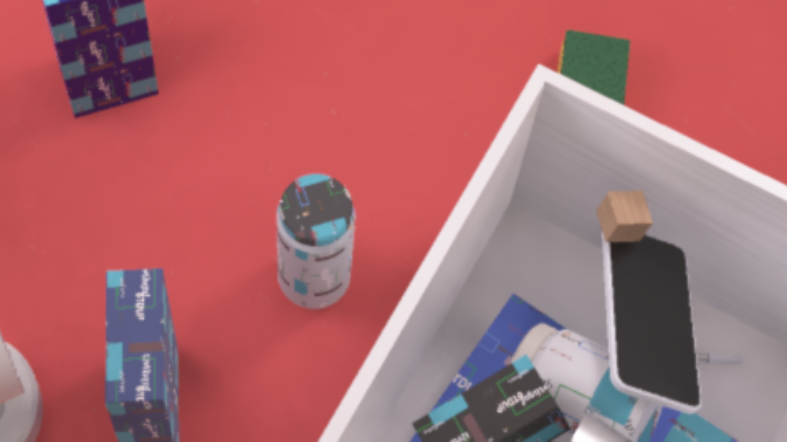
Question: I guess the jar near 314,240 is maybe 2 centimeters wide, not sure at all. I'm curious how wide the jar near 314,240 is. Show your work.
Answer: Distance from the camera: about 120.0 cm
Endpoints: (278, 240), (352, 240)
Apparent size = 352 - 278 = 74 px
Focal length: about 1560 px
Physical size = distance from the camera * apparent size / focal length = 120.0 * 74 / 1560 = 5.7 cm
